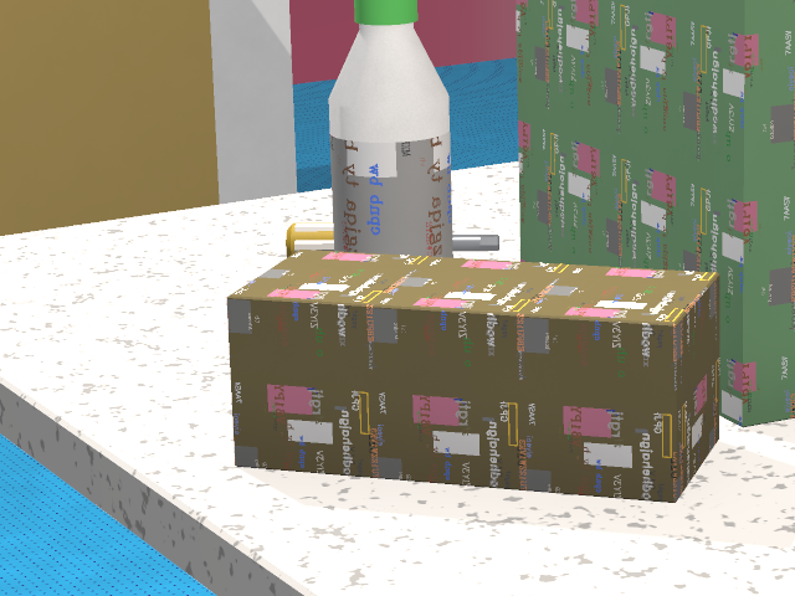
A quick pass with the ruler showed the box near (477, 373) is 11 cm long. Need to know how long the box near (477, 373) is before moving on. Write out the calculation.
Actual span = 11.0 cm (your figure)
So the length is 11.0 cm.
